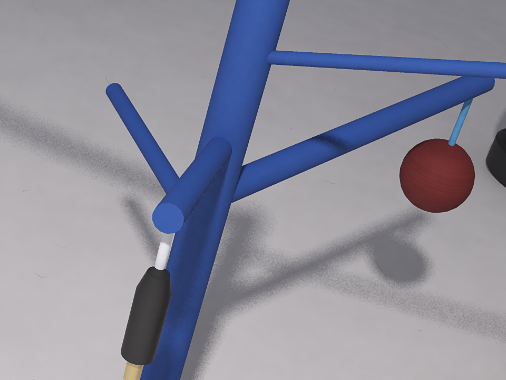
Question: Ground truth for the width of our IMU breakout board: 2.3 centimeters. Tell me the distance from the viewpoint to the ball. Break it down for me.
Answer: Actual size ≈ 3.9 cm
Endpoints: (402, 161), (471, 189)
Apparent size = √((471 - 402)² + (189 - 161)²) = 74 px
Focal length ≈ 920 px
Depth = focal length × actual size / apparent size = 920 × 3.9 / 74 = 48.5 cm
